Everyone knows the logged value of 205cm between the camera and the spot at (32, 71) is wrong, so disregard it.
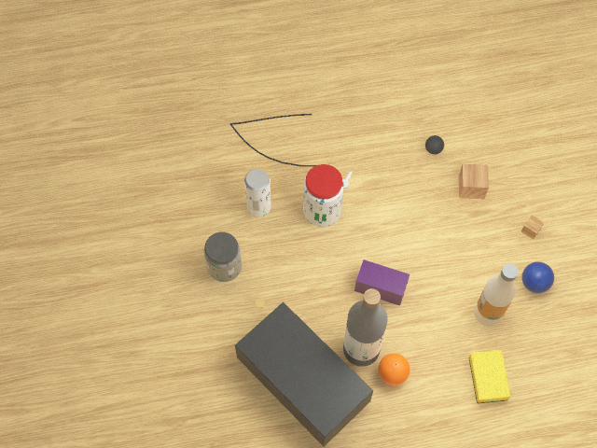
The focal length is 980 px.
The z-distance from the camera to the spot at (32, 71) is 232cm.
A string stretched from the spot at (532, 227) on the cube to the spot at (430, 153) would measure 28cm.
